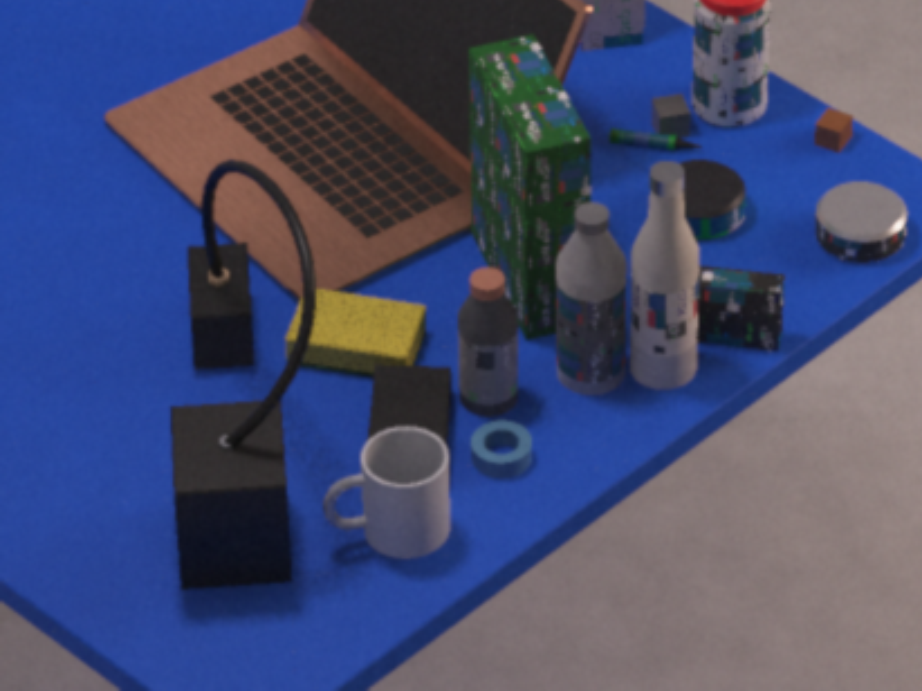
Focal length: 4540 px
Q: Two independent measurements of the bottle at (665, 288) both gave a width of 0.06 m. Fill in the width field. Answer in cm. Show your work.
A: Real size = 6.0 cm (your figure)
Answer: 6.0 cm
